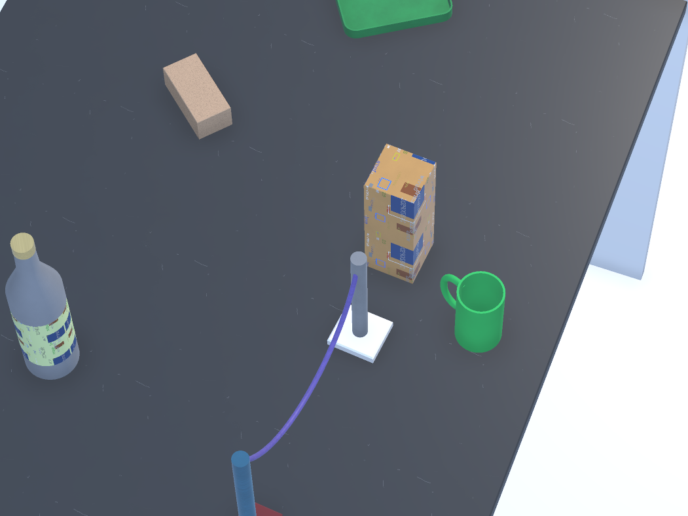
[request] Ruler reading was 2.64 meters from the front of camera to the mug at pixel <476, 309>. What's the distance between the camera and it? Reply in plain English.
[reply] You said it's 2.64 meters.
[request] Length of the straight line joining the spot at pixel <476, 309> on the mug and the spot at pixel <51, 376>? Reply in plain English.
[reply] It comes to 0.5 meters.
